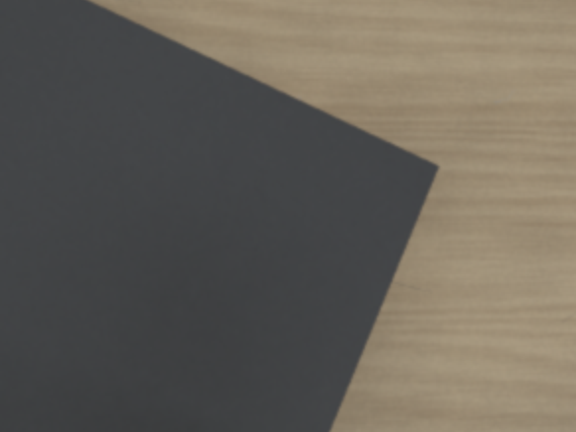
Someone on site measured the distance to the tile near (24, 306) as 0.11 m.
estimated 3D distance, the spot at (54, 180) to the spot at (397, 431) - 0.06 m.
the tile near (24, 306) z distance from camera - 0.11 m.
